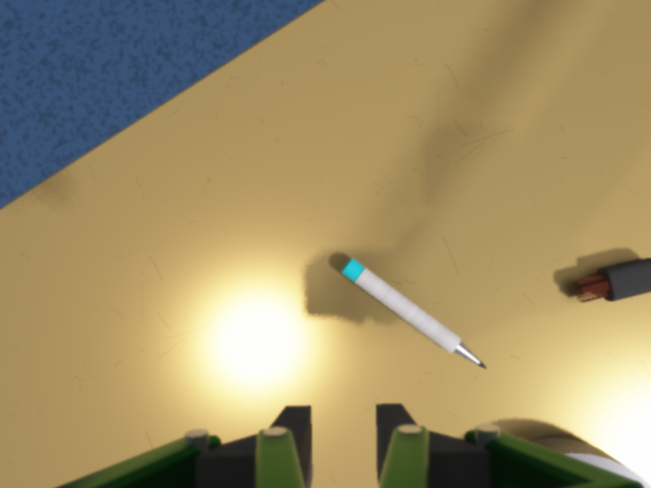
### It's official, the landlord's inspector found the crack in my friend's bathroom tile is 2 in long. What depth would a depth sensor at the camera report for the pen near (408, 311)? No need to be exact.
11 in or so.

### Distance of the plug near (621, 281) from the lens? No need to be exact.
It's roughly 10 in from the lens.

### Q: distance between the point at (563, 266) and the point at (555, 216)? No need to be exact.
Around 1 in, point to point.

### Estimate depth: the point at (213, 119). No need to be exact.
Around 11 in.

